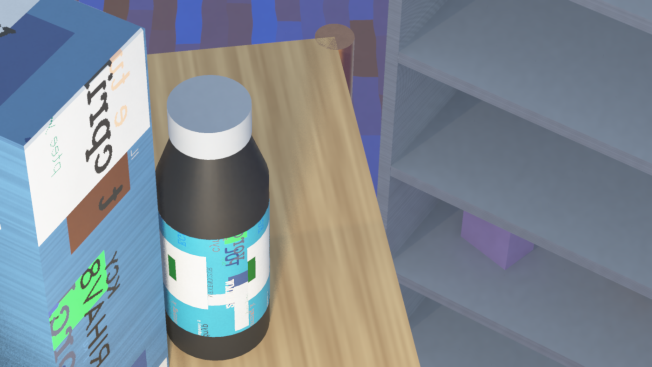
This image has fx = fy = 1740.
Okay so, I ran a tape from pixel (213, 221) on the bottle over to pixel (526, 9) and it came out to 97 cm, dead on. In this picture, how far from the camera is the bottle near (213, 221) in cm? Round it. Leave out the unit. 47
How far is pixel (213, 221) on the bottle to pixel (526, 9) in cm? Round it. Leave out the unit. 97
